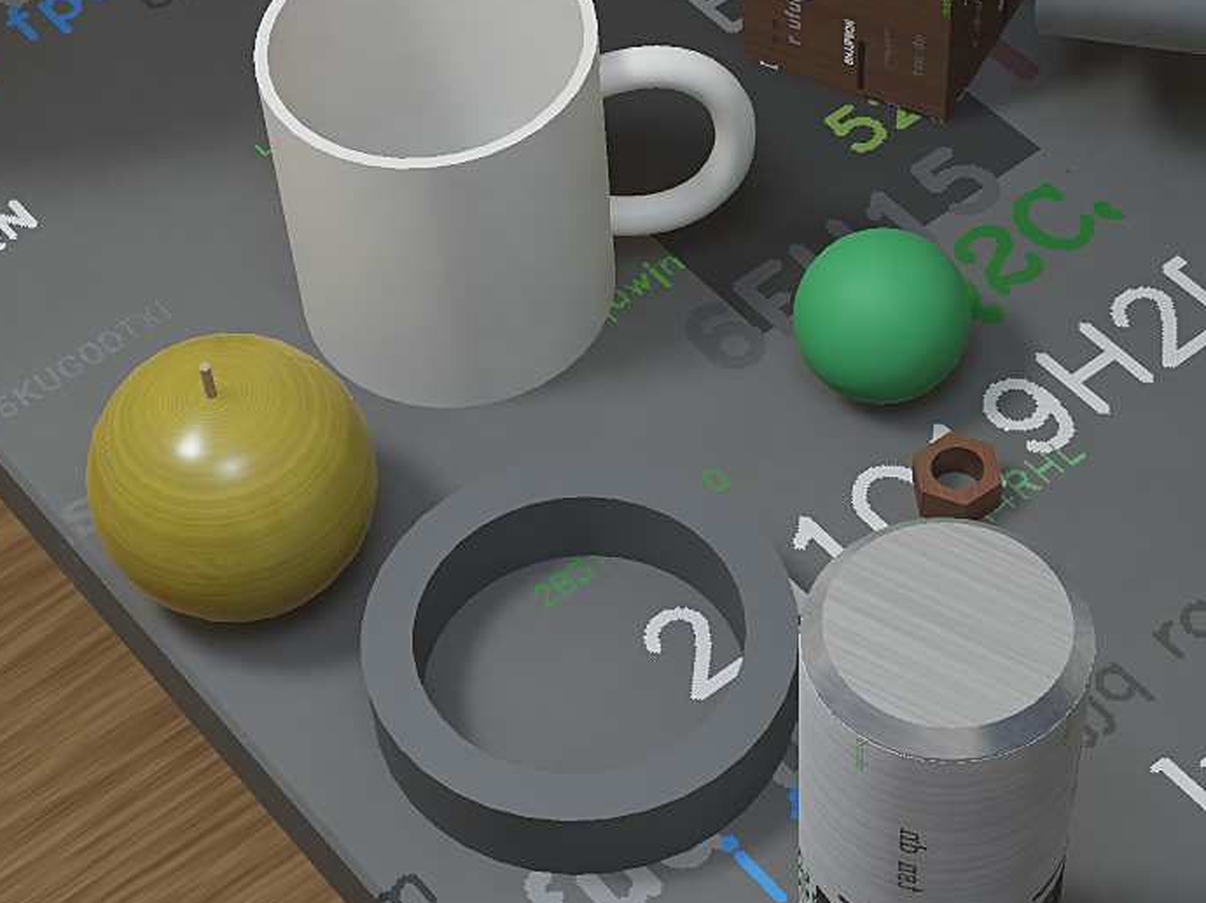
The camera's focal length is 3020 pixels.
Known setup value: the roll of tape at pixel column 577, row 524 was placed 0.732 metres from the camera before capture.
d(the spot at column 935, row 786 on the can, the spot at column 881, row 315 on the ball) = 0.2 metres
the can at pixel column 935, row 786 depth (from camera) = 0.553 metres
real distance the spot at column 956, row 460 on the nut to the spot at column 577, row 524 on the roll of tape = 0.095 metres
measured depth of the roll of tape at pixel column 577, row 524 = 0.732 metres
